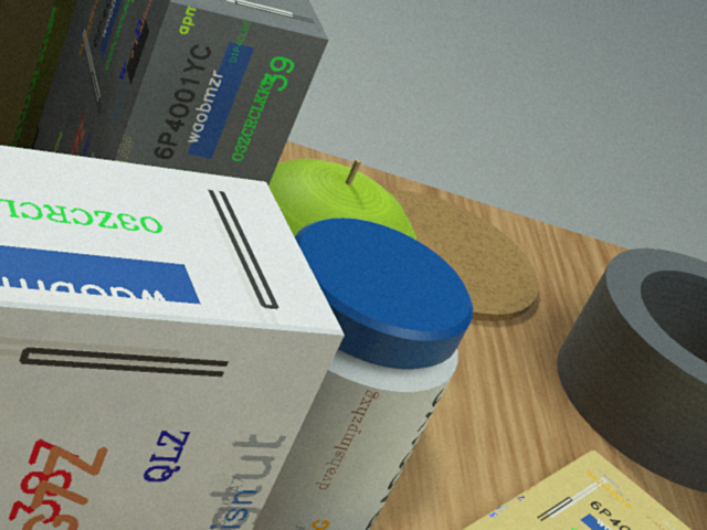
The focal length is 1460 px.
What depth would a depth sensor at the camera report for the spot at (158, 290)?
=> About 30.5 centimeters
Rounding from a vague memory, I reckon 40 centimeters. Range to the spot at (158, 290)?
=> About 30.5 centimeters
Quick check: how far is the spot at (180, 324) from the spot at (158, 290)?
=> About 0.9 centimeters
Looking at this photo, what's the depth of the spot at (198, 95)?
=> About 37.9 centimeters
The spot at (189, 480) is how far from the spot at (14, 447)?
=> About 4.3 centimeters
